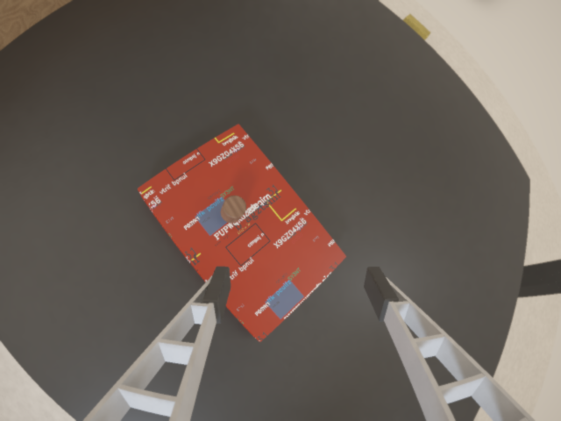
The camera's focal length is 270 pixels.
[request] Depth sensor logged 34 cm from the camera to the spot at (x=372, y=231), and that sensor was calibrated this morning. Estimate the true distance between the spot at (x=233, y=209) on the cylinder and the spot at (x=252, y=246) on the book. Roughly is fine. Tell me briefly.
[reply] 4 cm
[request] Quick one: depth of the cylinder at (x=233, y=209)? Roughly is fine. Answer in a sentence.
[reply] It's 24 cm away.
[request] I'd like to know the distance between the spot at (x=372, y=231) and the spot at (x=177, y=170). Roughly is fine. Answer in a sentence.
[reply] I get 25 cm.
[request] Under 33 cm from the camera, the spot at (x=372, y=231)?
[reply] no
